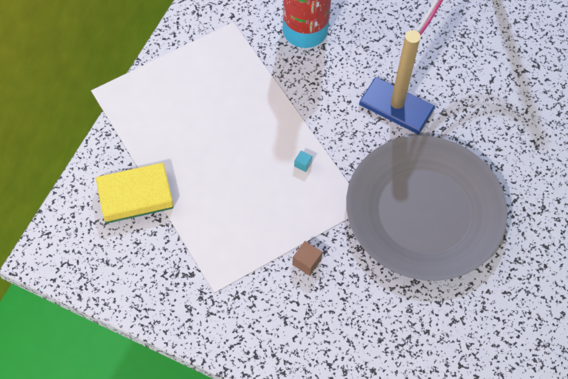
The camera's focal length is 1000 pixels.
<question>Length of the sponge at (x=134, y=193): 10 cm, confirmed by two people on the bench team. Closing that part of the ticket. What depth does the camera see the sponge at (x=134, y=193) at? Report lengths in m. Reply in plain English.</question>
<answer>1.44 m from the camera.</answer>
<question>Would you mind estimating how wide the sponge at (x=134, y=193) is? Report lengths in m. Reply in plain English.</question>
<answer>0.07 m</answer>
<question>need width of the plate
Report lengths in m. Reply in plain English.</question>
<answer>0.23 m wide.</answer>
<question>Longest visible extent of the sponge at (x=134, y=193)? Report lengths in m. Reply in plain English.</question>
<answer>It's 0.1 m long.</answer>
